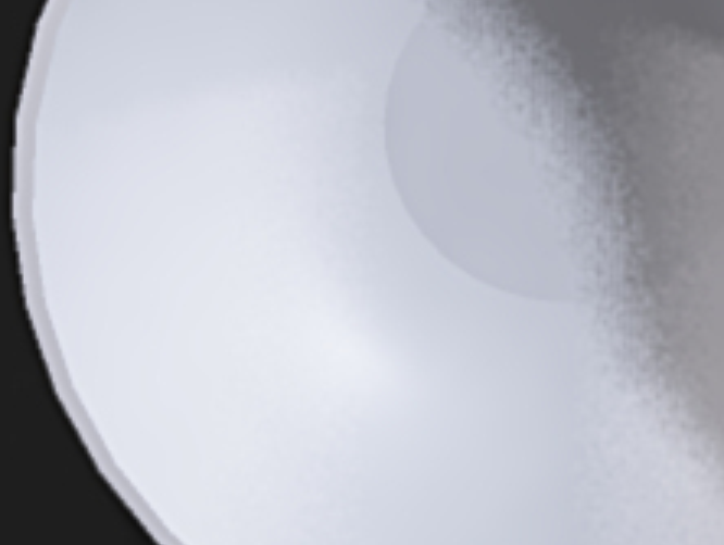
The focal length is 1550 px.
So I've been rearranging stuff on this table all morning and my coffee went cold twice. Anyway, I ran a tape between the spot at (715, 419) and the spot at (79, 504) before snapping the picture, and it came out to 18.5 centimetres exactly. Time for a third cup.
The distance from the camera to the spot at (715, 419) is 41.2 centimetres.
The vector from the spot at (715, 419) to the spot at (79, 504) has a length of 18.5 centimetres.
